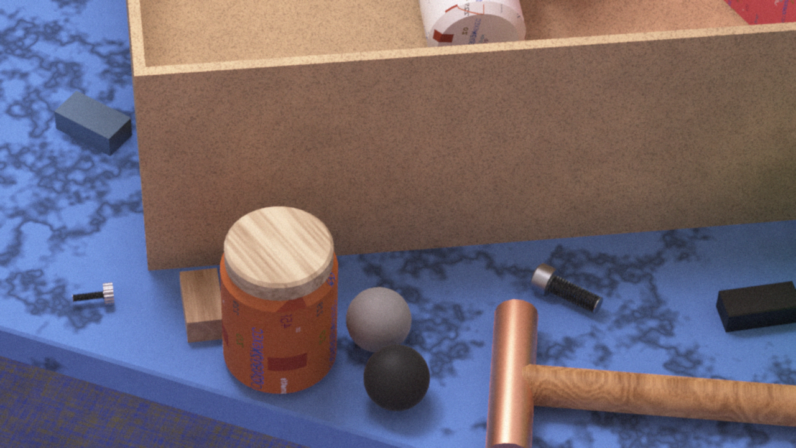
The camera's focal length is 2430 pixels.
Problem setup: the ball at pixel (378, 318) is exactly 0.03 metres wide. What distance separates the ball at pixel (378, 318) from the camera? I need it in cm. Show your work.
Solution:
Real size ≈ 3.0 cm, as given
Opposite edges: (347, 327), (409, 309)
Apparent size = √((409 − 347)² + (327 − 309)²) = 65 px
Depth = focal length × real size ÷ apparent size = 2430 × 3.0 ÷ 65 = 112.2 cm
